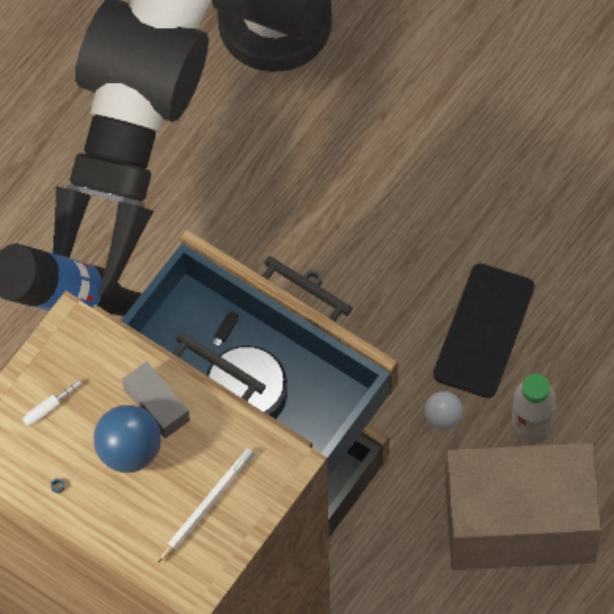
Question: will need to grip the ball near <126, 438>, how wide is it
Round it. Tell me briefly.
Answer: 7 cm wide.

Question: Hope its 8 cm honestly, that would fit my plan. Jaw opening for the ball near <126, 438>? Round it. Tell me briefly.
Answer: 7 cm

